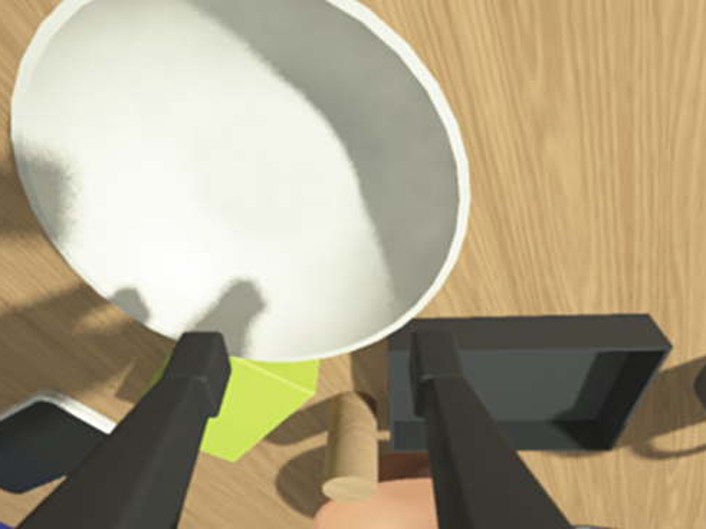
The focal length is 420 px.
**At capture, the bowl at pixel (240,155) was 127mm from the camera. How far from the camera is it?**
127mm

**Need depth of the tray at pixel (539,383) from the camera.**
189mm

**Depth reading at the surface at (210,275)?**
146mm

